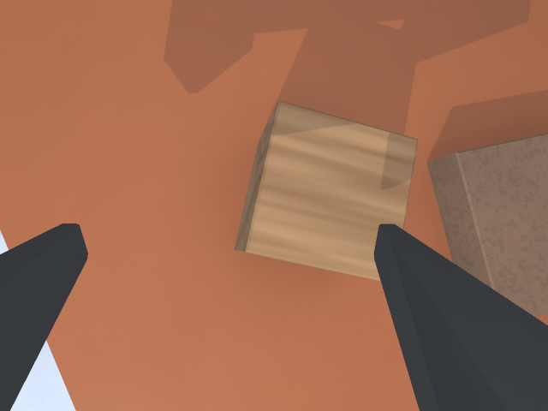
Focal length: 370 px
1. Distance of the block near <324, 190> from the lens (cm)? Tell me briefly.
Close to 12.1 cm.
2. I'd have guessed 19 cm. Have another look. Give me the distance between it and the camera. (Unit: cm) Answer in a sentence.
That's 12.1 cm.
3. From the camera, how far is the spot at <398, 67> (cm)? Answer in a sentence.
The camera is 18.9 cm from the spot at <398, 67>.
